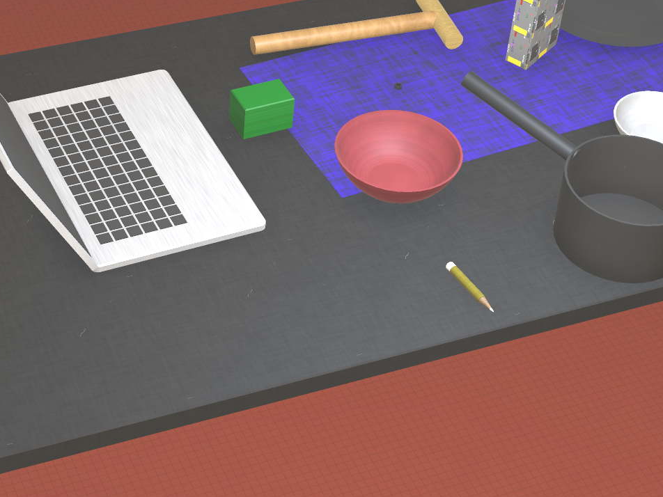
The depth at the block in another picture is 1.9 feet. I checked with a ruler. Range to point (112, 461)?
9 feet
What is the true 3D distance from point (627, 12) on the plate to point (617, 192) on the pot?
1.3 feet
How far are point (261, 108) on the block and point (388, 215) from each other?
0.7 feet
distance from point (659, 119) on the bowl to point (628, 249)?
1.1 feet
